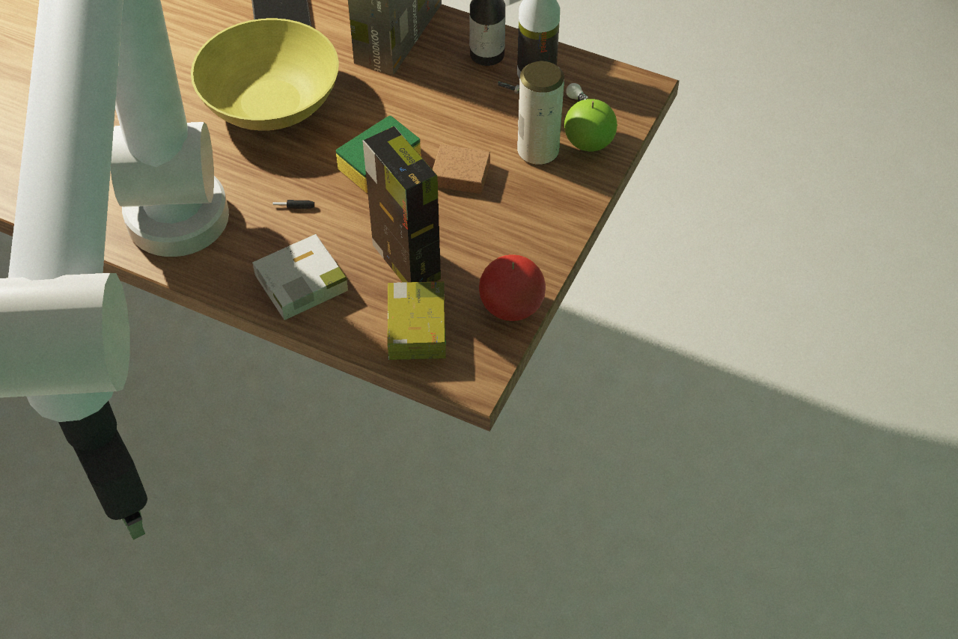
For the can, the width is 0.05 metres.
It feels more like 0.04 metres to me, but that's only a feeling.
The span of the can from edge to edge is 0.05 metres.
